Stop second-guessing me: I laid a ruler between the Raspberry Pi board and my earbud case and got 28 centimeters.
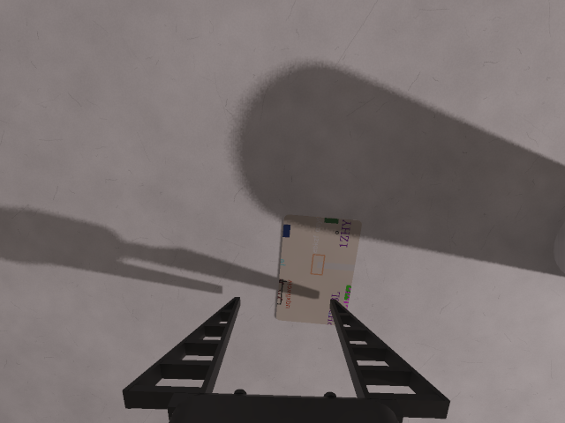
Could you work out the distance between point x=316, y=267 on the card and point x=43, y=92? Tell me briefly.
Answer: Approximately 21.3 centimeters.
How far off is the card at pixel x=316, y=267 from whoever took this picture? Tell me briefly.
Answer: Maybe 14.9 centimeters.
